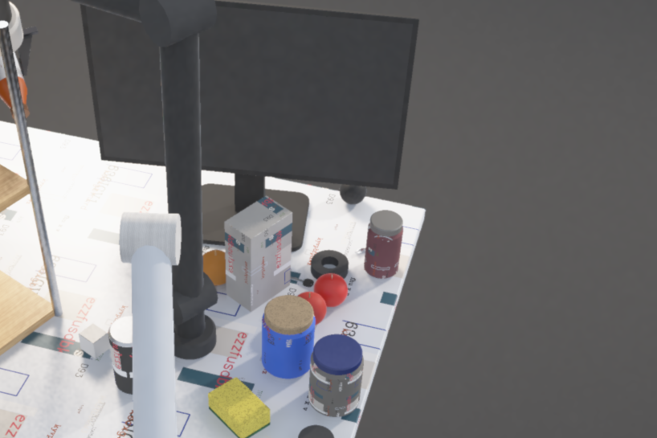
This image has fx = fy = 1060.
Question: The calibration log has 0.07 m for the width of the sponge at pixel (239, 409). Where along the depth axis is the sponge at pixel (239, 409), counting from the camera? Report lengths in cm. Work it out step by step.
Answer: Actual span ≈ 7.0 cm, as given
Endpoints: (224, 423), (253, 394)
Span in the image = √((253 - 224)² + (423 - 394)²) = 41 px
Distance = focal length · actual span / span in the image = 1060 · 7.0 / 41 = 181.0 cm
